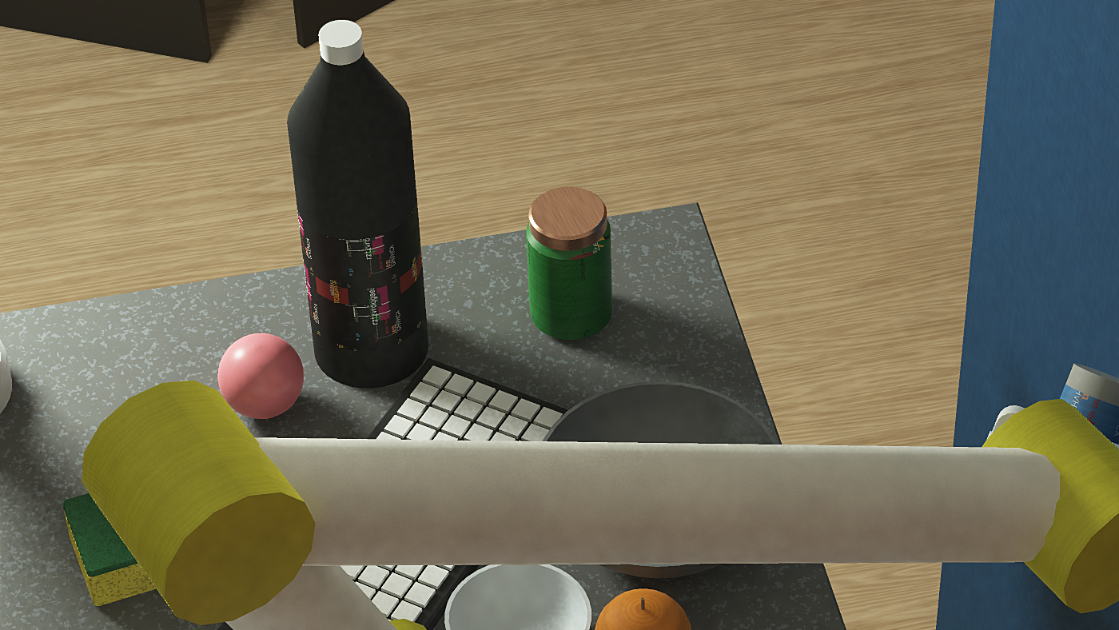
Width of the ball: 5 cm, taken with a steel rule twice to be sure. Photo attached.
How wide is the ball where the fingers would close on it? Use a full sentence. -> Edge to edge, the ball spans 5 cm.
